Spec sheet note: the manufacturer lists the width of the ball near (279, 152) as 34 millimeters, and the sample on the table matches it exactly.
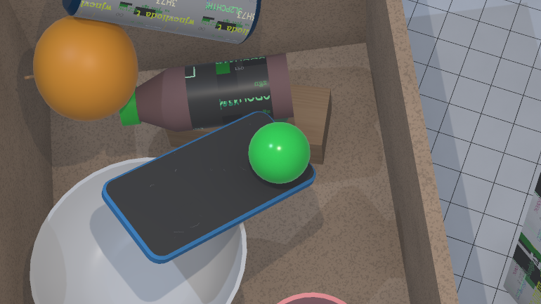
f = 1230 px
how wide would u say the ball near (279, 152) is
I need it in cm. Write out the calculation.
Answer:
Actual span ≈ 3.4 cm, as given
There's nothing to calculate: the width is 3.4 cm.
